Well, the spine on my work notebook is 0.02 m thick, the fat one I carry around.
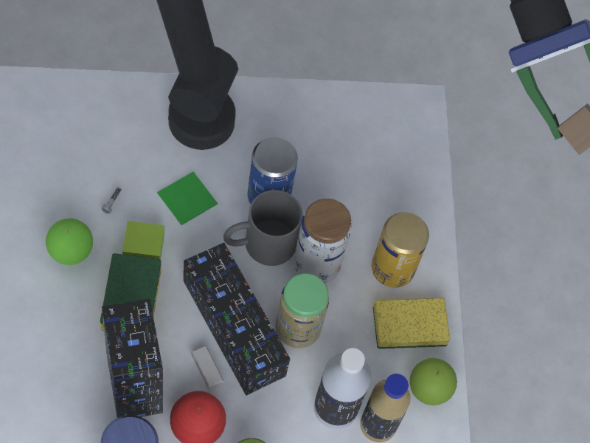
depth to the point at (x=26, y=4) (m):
2.87
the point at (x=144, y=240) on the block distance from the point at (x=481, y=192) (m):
1.06
